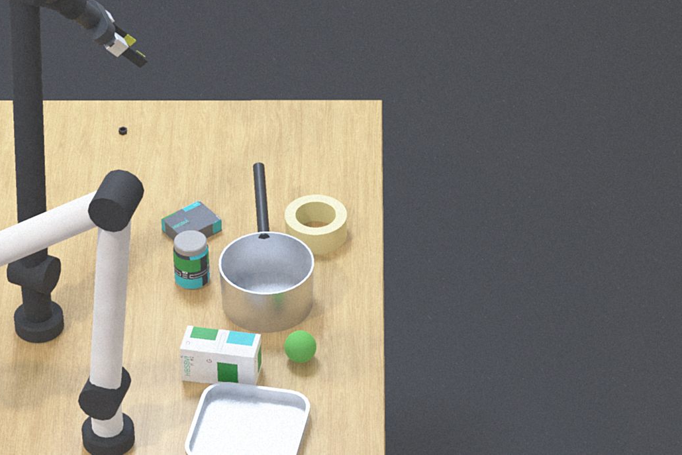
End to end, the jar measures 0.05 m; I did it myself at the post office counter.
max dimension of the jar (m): 0.05
